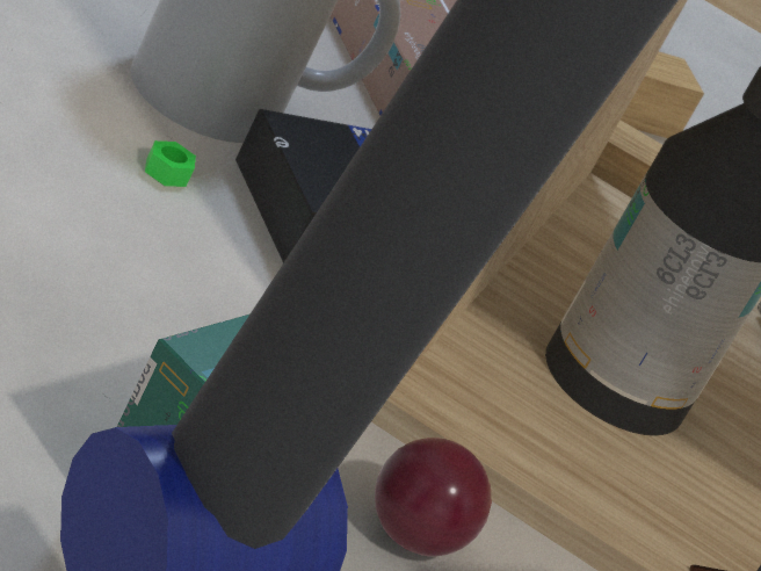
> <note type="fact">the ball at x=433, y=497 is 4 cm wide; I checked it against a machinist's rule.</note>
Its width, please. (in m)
0.04 meters wide.
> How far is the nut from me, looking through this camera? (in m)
That's 0.942 meters.
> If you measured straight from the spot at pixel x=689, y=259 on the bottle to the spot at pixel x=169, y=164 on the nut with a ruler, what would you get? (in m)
I get 0.216 meters.
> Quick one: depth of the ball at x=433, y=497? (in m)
That's 0.783 meters.
